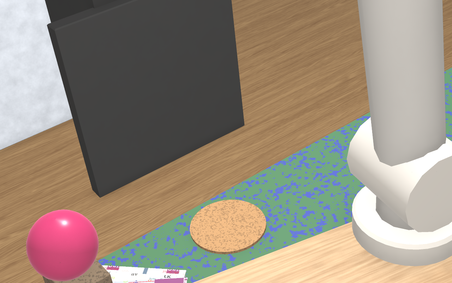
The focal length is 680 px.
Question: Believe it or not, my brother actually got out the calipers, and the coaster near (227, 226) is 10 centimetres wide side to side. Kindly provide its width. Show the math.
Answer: Real size ≈ 10.0 cm (given)
Answer: 10.0 cm
